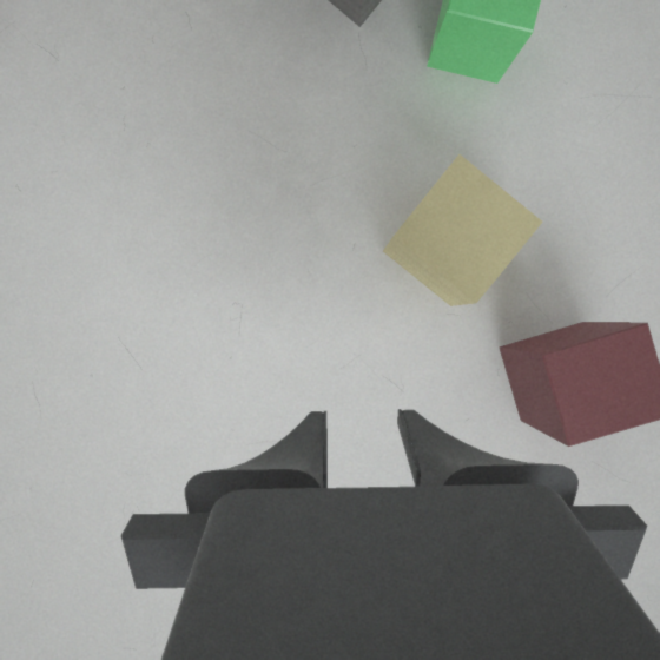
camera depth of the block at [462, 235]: 12.3cm
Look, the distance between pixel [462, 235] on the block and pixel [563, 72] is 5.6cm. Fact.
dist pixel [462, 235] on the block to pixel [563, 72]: 5.6cm
